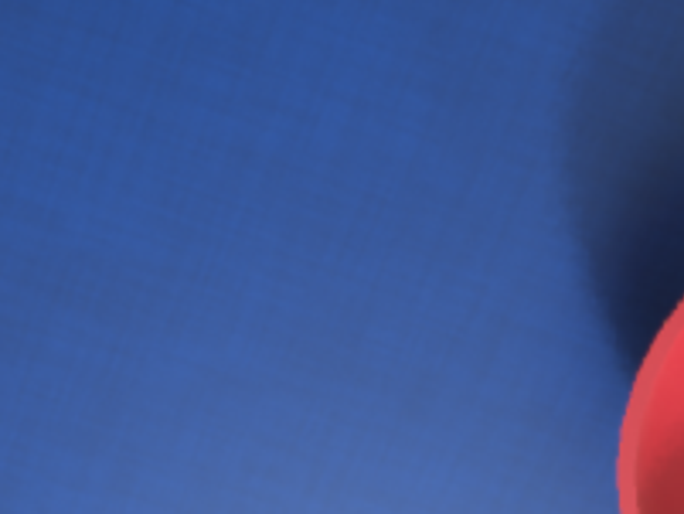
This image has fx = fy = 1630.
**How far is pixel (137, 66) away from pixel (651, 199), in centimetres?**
9.6 centimetres

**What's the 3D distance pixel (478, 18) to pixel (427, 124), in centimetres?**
2.1 centimetres

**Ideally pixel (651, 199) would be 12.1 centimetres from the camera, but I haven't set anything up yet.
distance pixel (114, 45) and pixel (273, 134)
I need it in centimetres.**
3.3 centimetres

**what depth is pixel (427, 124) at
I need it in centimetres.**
29.3 centimetres

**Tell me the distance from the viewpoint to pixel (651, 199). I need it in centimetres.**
30.2 centimetres

